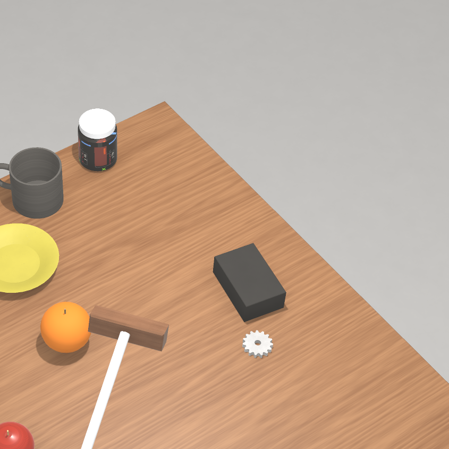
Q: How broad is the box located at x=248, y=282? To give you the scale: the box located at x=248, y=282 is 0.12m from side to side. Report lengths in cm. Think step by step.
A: Actual span ≈ 12.0 cm (given)
So the width is 12.0 cm.
